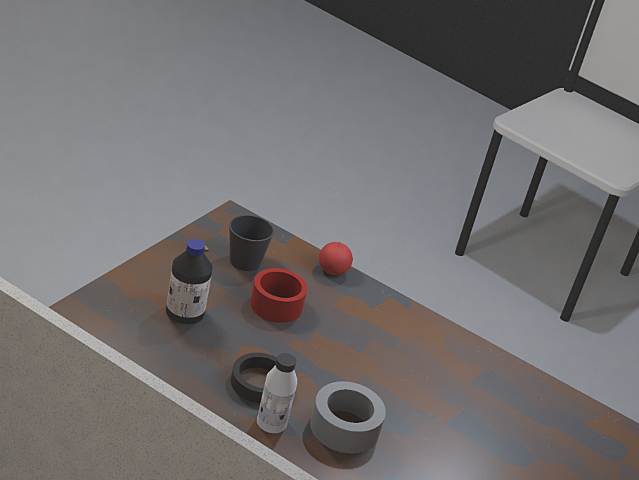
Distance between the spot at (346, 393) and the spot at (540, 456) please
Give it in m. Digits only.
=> 0.33
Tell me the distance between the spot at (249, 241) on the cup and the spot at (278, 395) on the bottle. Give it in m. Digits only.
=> 0.41
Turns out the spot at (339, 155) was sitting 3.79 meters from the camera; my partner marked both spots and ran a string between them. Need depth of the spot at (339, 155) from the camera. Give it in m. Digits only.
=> 3.79
